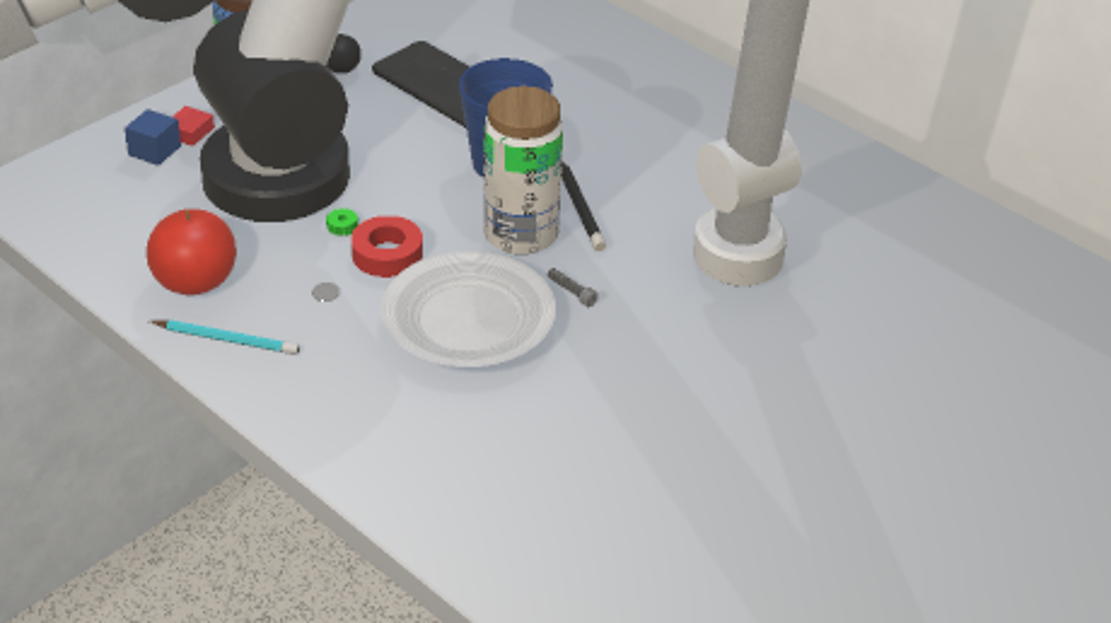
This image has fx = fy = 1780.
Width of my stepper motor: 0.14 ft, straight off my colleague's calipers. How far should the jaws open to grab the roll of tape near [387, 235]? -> 0.2 ft
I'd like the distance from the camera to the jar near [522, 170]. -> 4.9 ft
